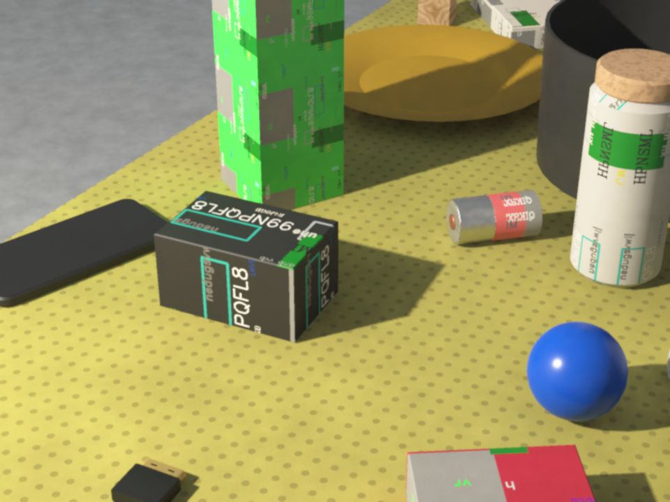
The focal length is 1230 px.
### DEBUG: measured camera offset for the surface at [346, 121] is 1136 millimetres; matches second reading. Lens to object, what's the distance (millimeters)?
1136

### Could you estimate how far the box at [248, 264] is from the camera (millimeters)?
817

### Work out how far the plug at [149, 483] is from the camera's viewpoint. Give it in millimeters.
700

